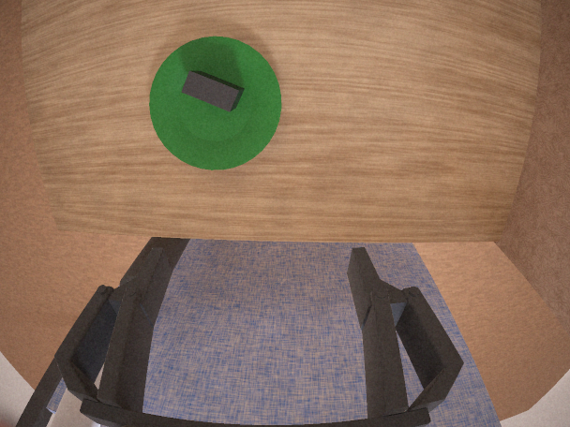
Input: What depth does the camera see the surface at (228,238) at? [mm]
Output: Maybe 491 millimeters.
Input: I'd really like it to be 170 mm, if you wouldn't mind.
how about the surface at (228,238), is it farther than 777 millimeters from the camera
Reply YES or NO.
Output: NO
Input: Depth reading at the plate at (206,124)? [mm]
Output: 398 millimeters.
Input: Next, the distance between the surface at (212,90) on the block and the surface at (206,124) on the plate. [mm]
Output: Just about 71 millimeters.
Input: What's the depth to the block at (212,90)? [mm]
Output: Approximately 336 millimeters.
